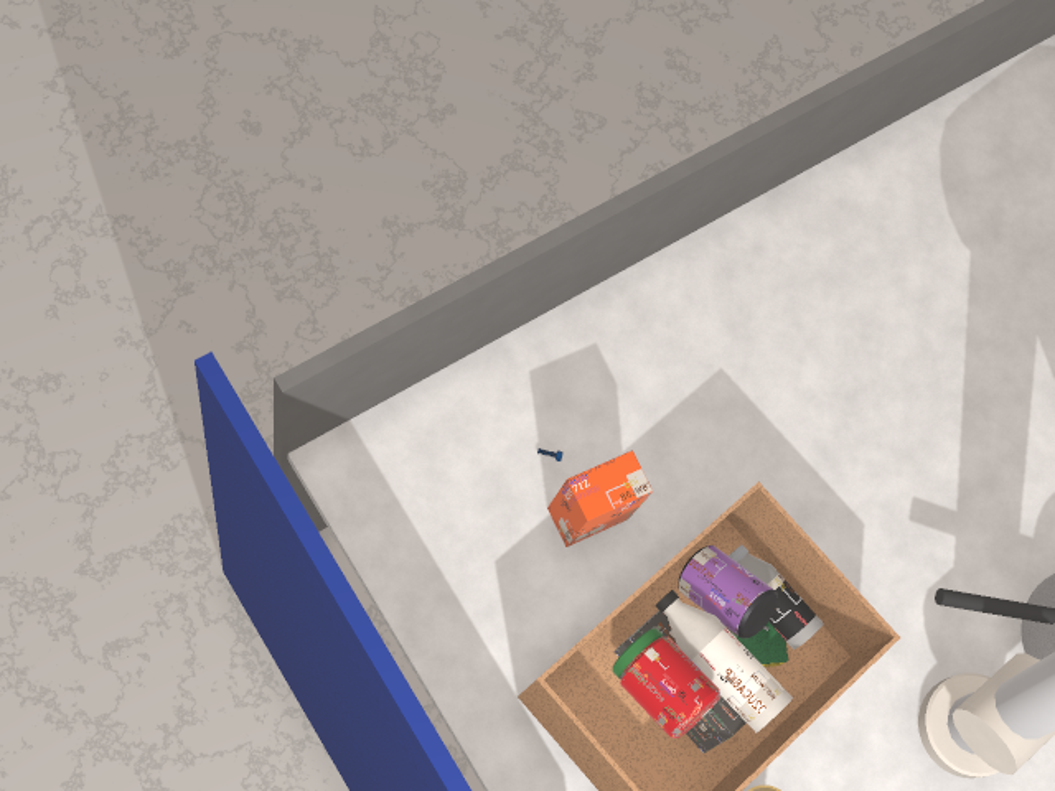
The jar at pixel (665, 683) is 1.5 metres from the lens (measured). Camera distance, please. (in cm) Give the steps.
Depth ≈ 150.0 cm, as given
Answer: 150.0 cm
